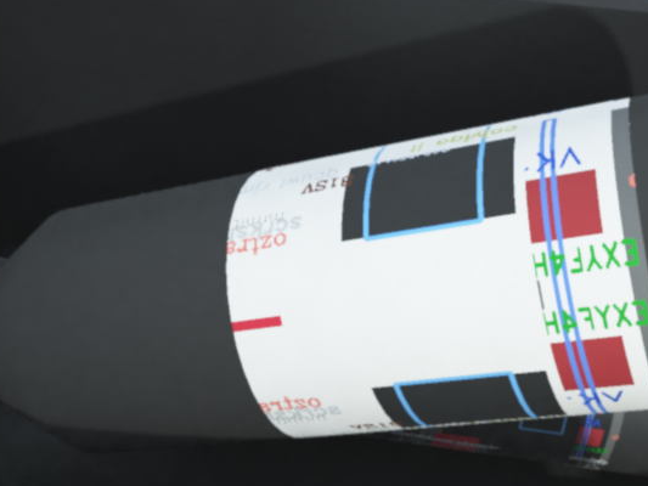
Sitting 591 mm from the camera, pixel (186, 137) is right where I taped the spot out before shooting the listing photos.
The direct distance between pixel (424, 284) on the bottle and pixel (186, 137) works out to 262 mm.
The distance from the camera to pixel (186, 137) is 591 mm.
